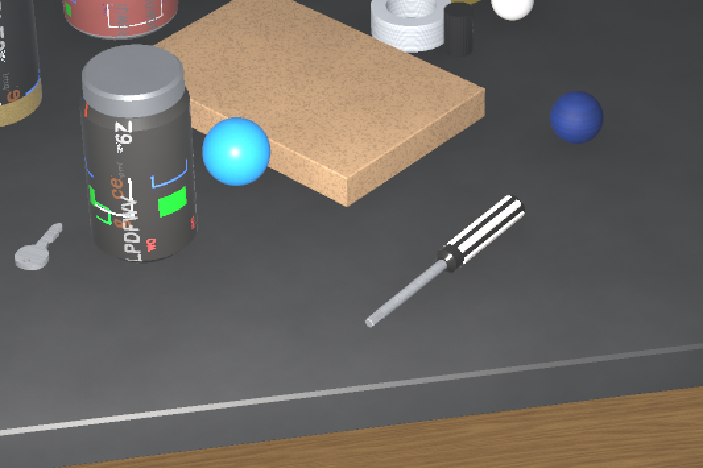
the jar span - 0.12 m
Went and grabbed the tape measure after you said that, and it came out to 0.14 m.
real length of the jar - 0.14 m
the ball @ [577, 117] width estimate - 0.04 m
